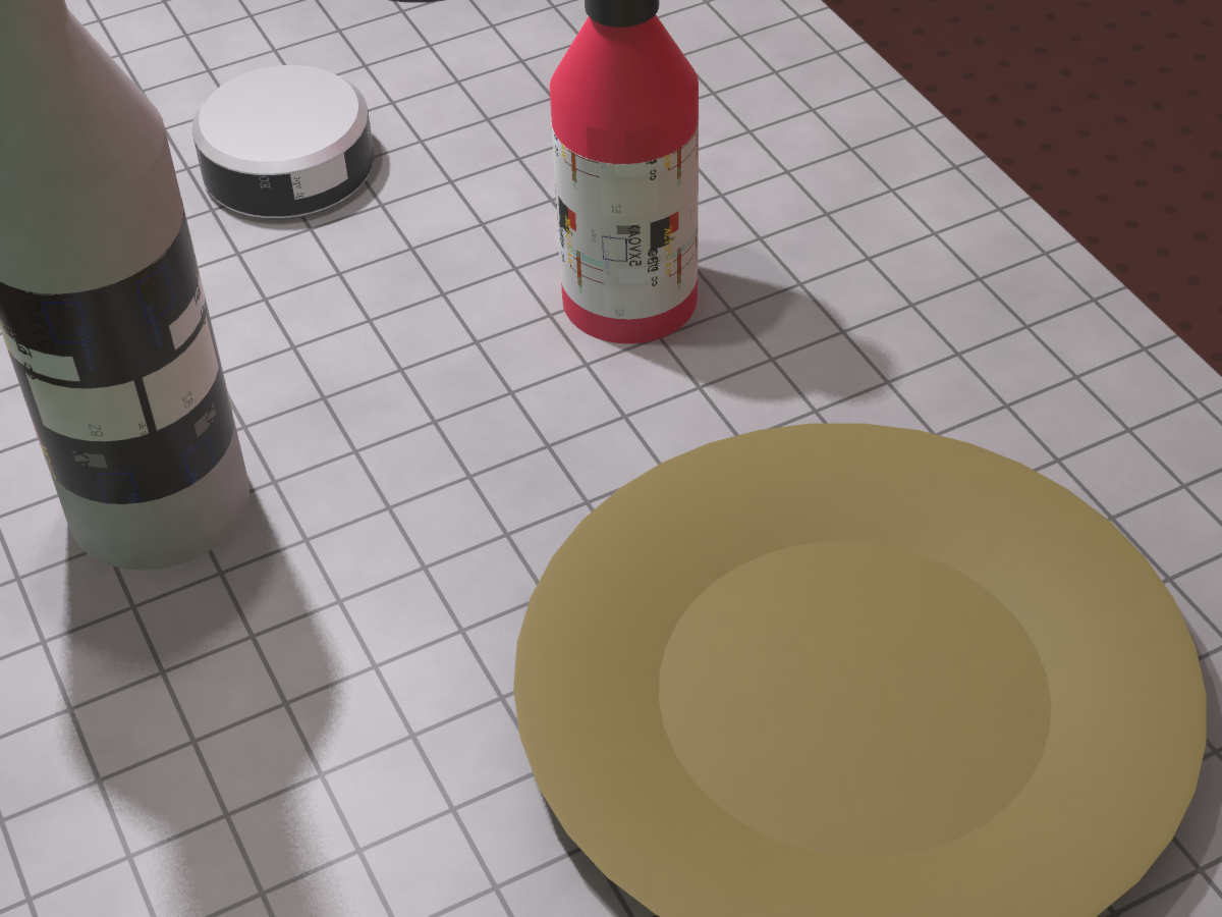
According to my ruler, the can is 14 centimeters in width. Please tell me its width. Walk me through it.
Real size = 14.0 cm (your figure)
No estimate is needed, so the answer is 14.0 cm.
